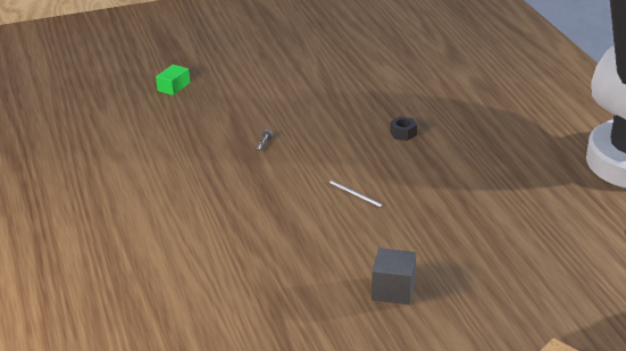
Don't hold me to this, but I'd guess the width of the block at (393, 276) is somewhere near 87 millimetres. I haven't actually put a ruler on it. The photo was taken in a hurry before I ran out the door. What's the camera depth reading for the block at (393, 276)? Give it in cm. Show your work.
Actual size ≈ 4.7 cm
Endpoints: (371, 273), (415, 278)
Size in pixels = sqrt((415 - 371)^2 + (278 - 273)^2) = 44 px
Focal length ≈ 1040 px
Depth = focal length * actual size / size in pixels = 1040 * 4.7 / 44 = 111.1 cm
